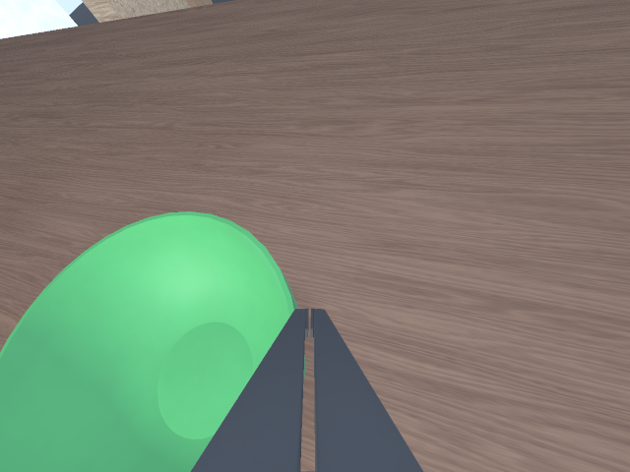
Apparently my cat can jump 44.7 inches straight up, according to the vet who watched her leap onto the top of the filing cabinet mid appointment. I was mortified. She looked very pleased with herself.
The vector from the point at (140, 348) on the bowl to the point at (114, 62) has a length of 22 inches.
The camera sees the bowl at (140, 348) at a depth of 9.5 inches.
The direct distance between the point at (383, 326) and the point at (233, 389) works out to 4.7 inches.
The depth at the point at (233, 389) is 8.5 inches.
